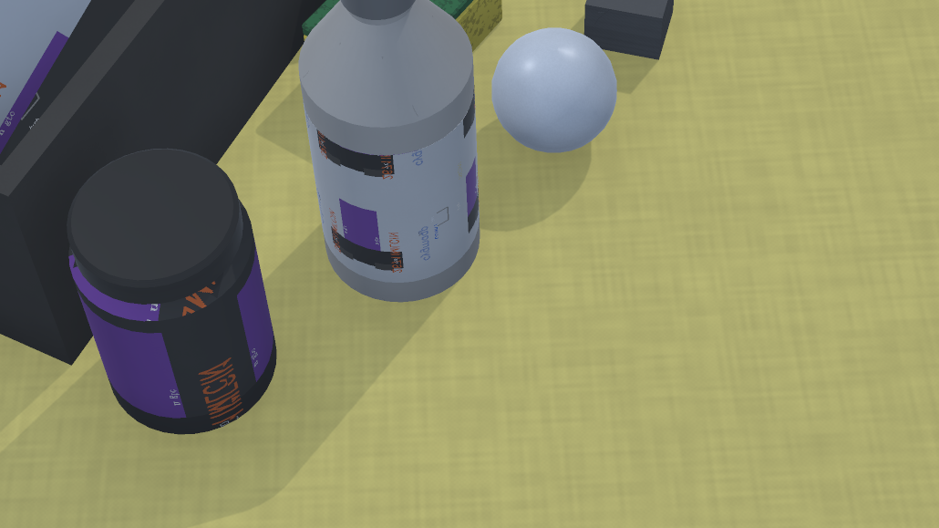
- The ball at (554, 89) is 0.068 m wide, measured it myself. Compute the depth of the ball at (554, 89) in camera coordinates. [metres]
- The camera is 0.974 m from the ball at (554, 89).
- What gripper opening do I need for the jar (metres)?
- 0.085 m wide.
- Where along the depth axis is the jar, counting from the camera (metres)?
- Depth: 0.825 m.
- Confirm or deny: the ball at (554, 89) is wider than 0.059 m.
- yes
